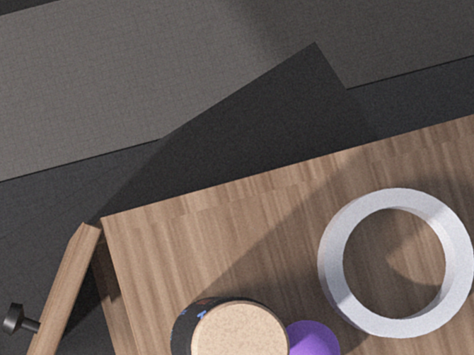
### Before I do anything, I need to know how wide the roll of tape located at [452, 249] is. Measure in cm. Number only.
10.4

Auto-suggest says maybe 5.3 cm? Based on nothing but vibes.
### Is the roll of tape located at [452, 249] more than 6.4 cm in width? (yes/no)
yes

